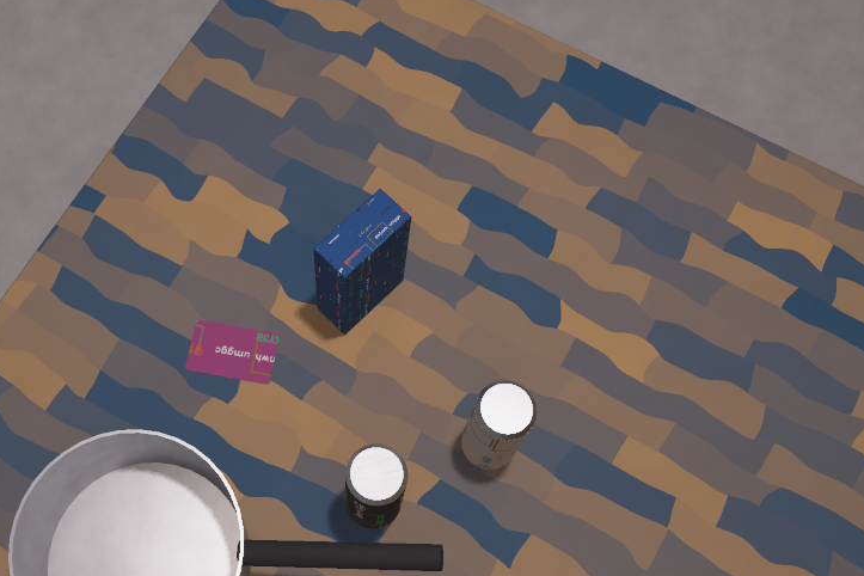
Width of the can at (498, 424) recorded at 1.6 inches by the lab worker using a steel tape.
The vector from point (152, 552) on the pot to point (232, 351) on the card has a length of 7 inches.
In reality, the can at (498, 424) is 1.6 inches wide.
